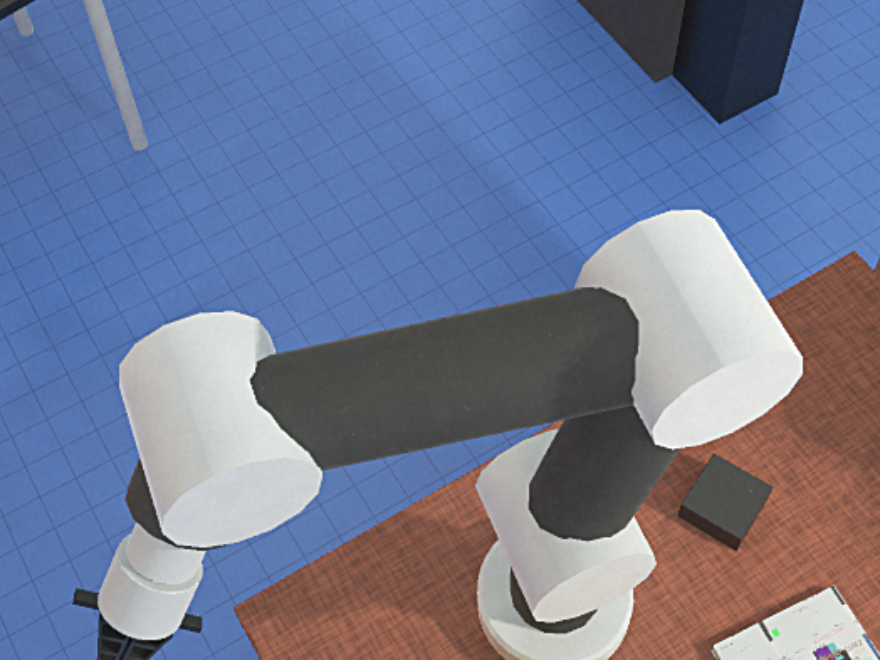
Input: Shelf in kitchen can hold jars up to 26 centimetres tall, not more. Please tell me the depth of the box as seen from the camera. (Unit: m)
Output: Around 1.24 metres.
